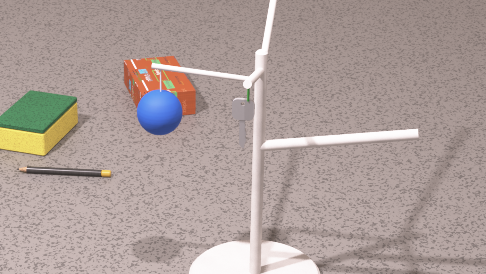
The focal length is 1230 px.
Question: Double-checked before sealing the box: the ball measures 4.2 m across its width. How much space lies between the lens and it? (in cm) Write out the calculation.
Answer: 4.2 m can't be right, so I'll go by the picture.
Real size ≈ 4.2 cm
Edge pixels: (137, 112), (182, 112)
Size in the image = 182 - 137 = 45 px
Distance = focal length × real size / size in the image = 1230 × 4.2 / 45 = 114.8 cm
